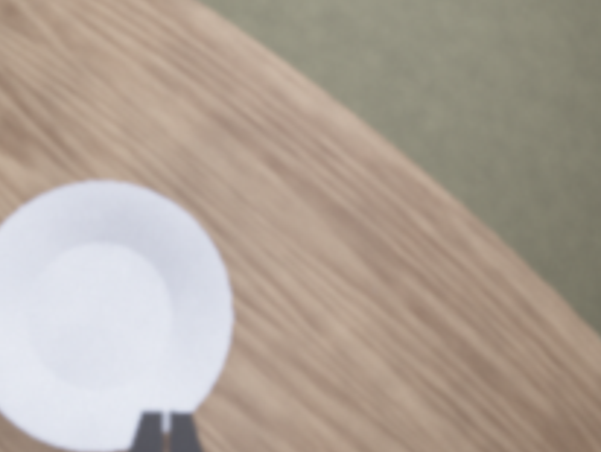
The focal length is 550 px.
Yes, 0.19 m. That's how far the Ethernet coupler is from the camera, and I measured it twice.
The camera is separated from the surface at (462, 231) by 0.36 m.
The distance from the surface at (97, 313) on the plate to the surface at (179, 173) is 0.1 m.
